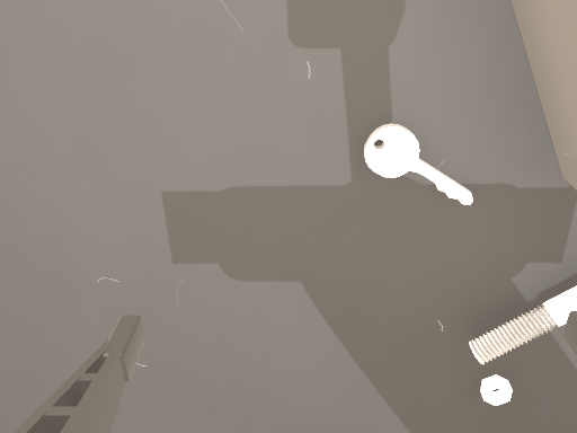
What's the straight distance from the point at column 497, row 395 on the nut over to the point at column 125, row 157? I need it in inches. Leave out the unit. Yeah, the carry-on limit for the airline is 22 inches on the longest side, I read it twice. 8.3
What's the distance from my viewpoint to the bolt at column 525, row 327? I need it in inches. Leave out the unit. 8.9
